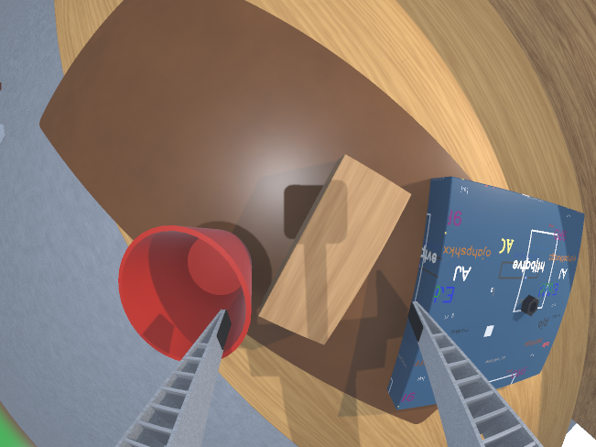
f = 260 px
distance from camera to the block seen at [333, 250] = 18.3 cm
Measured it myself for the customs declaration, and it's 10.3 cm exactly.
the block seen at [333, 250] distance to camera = 10.3 cm
